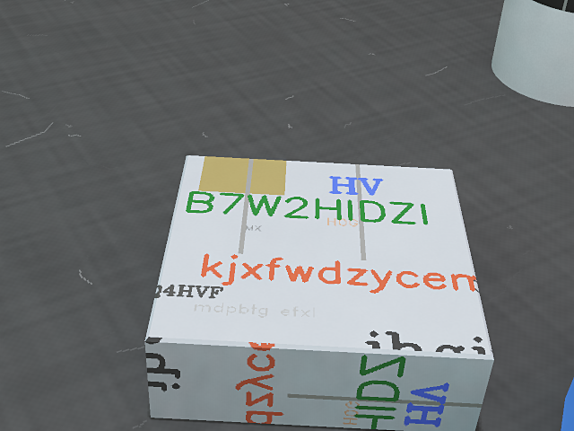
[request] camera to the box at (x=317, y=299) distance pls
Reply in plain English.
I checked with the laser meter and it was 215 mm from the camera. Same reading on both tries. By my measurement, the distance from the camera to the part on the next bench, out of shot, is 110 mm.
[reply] According to the information above, 215 mm.
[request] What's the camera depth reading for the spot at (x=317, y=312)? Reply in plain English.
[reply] It's 211 mm away.
